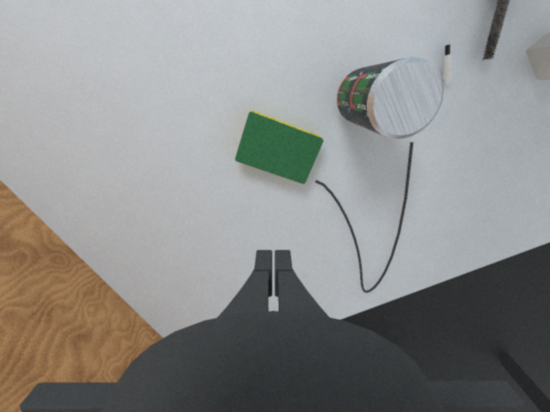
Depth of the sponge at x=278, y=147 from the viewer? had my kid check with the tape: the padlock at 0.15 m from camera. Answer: 0.327 m
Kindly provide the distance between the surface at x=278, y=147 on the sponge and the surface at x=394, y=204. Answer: 0.208 m
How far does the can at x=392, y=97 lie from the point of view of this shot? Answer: 0.219 m
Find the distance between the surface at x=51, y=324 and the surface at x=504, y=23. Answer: 0.688 m
